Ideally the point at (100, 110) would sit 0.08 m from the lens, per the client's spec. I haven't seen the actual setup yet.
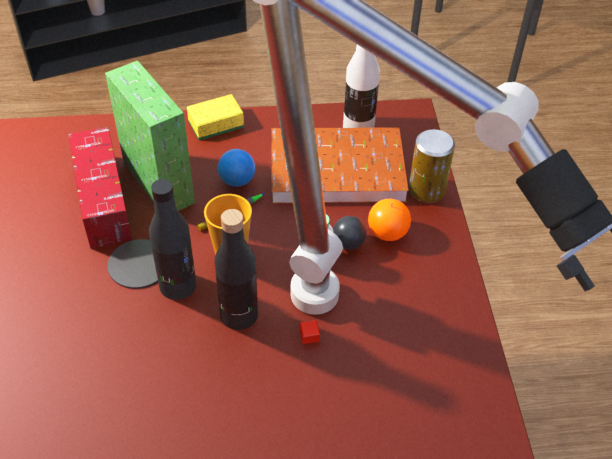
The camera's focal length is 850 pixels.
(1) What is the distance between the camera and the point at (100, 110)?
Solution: The point at (100, 110) is at a depth of 3 m.
